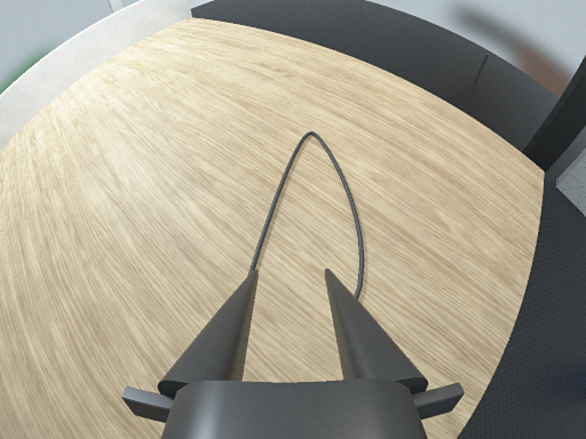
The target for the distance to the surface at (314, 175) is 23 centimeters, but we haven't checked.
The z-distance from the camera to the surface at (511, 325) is 21.4 centimeters.
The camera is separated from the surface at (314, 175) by 31.4 centimeters.
